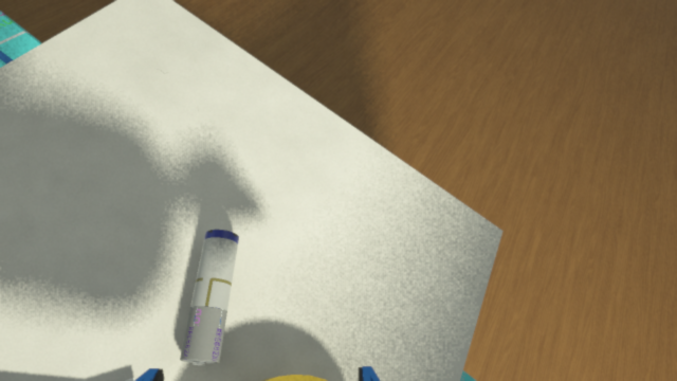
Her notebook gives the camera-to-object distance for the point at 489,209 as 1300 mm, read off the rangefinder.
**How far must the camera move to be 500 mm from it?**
800 mm

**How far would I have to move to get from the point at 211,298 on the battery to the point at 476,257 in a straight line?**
207 mm

